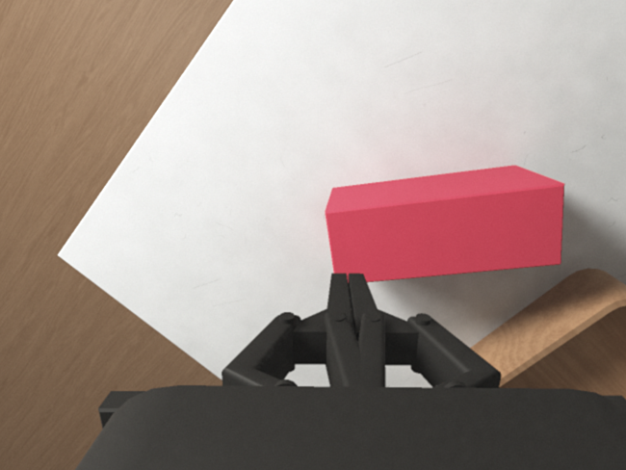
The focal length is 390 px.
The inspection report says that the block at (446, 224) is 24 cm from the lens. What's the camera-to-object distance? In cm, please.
24

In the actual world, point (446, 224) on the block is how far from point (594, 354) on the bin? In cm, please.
22

